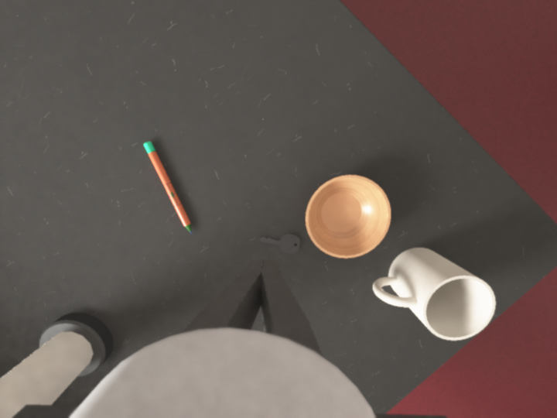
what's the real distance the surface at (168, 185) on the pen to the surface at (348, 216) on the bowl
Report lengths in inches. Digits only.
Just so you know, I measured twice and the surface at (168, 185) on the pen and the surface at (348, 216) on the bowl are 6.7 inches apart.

6.7

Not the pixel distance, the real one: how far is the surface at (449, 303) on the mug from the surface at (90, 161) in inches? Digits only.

14

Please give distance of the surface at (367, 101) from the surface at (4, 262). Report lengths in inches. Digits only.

15.1

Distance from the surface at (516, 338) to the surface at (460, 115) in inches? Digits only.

29

